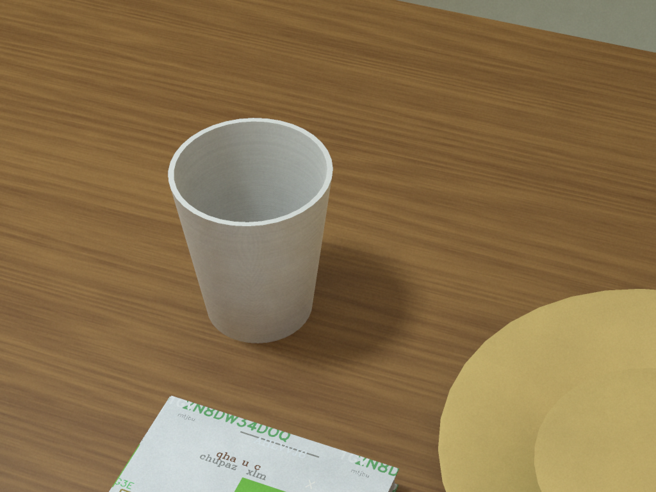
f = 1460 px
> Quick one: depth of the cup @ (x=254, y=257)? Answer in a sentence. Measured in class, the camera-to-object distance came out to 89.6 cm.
Along the camera's viewing axis, the cup @ (x=254, y=257) is 89.6 cm out.
